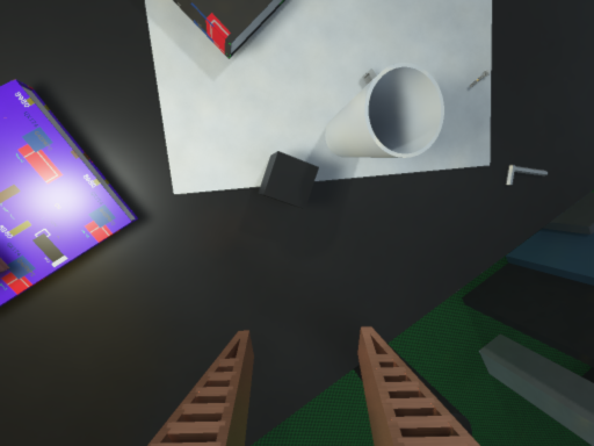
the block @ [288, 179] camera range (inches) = 11
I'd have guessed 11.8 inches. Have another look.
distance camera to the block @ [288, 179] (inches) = 11
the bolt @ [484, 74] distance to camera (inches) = 14.4
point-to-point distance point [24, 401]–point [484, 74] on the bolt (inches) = 24.6
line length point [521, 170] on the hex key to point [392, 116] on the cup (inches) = 9.7
